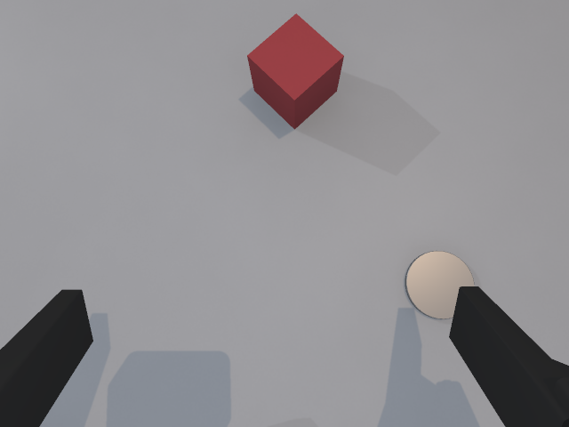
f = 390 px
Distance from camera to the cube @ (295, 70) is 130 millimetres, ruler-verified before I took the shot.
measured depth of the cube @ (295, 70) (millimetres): 130
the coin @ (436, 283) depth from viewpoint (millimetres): 135
